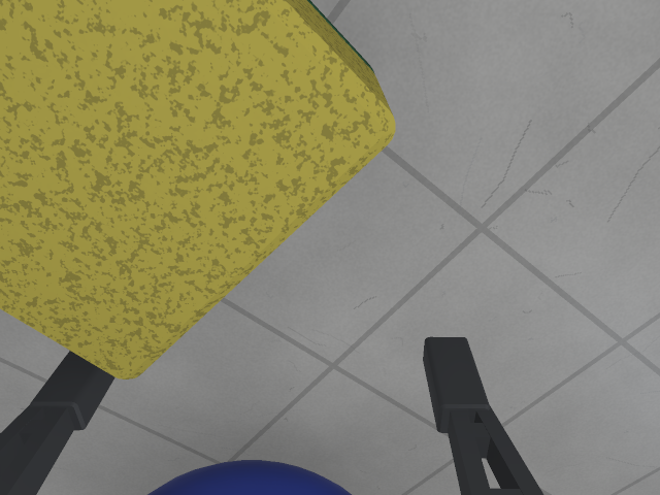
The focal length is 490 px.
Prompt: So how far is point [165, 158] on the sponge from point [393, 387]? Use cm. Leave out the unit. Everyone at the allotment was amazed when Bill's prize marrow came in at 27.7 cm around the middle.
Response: 10.3

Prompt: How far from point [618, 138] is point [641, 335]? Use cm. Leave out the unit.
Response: 6.1

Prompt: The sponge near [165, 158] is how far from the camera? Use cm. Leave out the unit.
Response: 6.8

